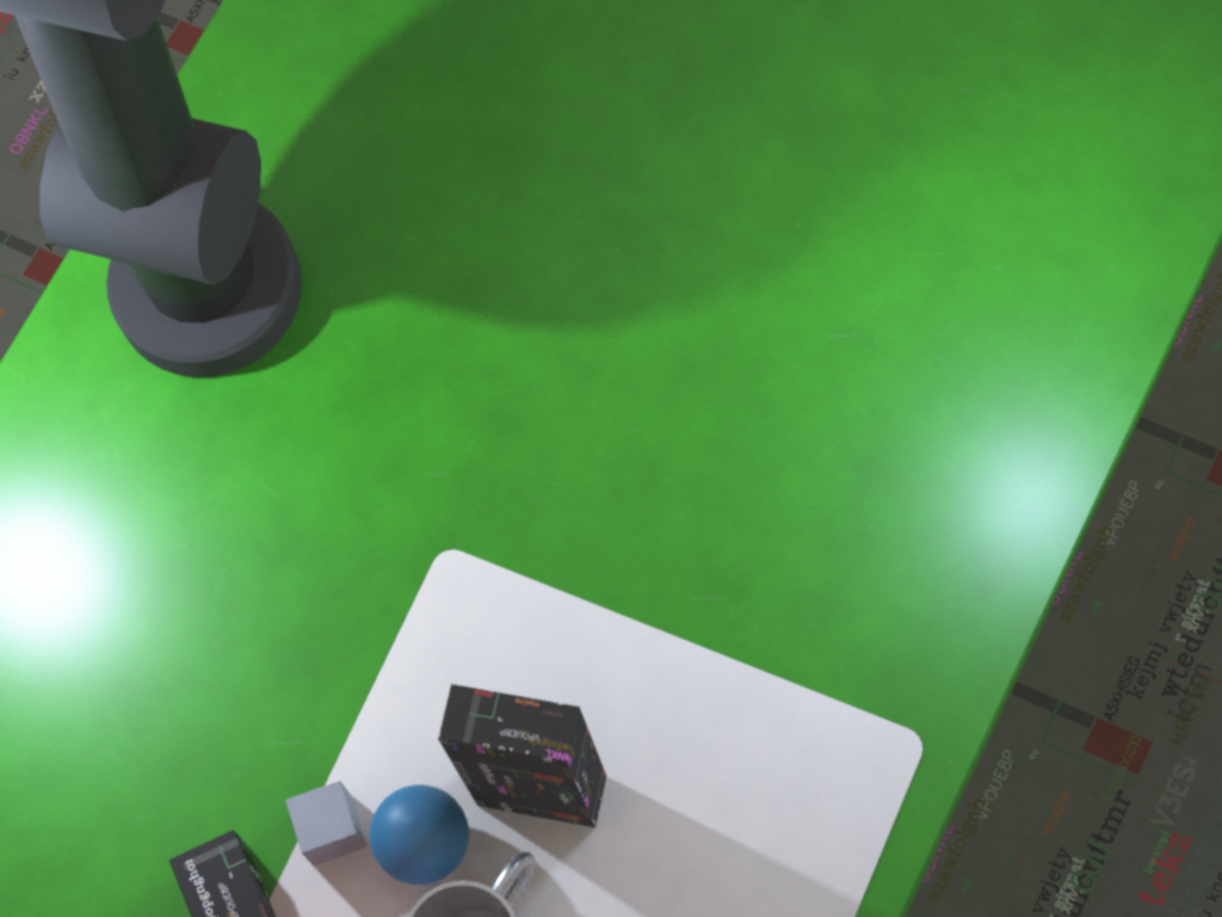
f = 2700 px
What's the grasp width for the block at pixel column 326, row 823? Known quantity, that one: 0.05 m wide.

0.05 m.

